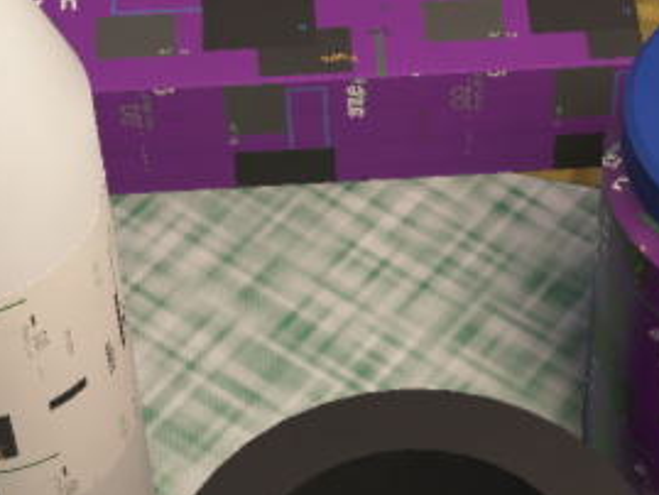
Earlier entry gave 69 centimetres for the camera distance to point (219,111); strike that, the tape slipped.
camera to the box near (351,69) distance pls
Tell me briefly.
Close to 60.2 centimetres.
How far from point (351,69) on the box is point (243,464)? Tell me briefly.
Approximately 12.6 centimetres.
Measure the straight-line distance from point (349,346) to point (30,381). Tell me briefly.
Roughly 12.8 centimetres in a straight line.
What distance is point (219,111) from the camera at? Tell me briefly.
Looks like 60.8 centimetres.
